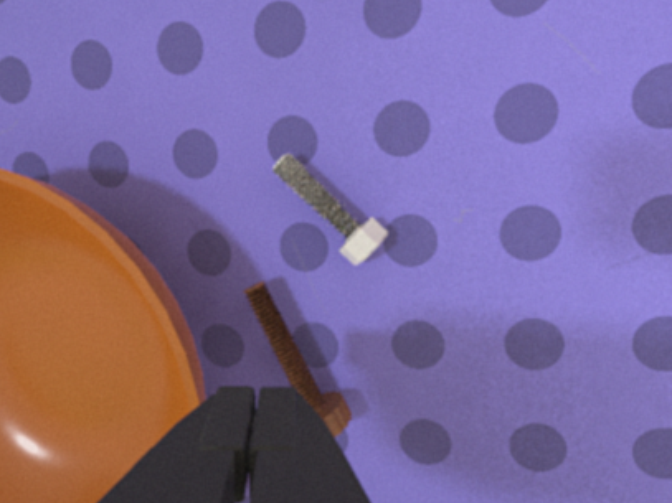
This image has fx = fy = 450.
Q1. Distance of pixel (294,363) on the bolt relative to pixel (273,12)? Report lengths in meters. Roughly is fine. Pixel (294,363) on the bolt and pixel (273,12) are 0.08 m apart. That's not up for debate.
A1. 0.08 m

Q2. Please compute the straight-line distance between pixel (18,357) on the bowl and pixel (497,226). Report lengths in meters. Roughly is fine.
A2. About 0.14 m

